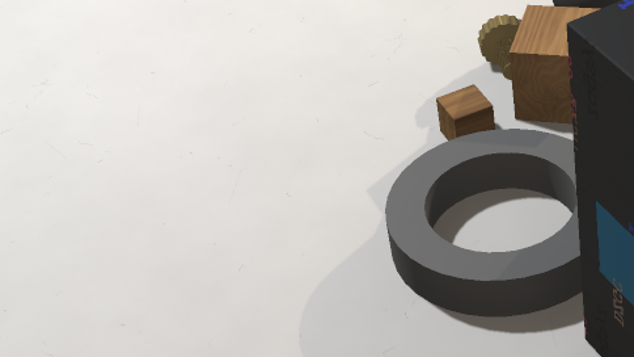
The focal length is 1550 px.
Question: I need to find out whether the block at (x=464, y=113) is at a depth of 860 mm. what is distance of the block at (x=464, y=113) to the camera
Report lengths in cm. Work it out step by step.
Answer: Real span: about 3.0 cm
Edge pixels: (439, 117), (491, 105)
Apparent span = sqrt((491 - 439)^2 + (117 - 105)^2) = 53 px
Distance = focal length * real span / apparent span = 1550 * 3.0 / 53 = 87.7 cm
